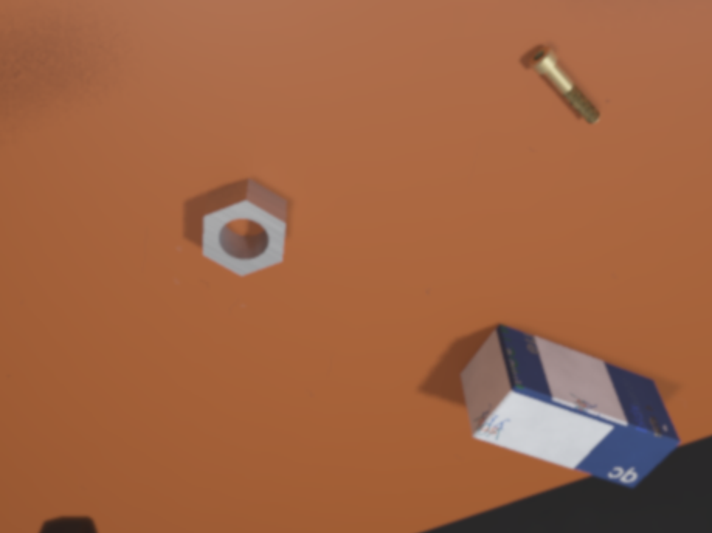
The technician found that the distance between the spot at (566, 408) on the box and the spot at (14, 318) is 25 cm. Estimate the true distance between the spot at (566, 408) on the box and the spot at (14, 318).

25 cm

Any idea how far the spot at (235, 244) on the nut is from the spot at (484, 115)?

11.4 cm

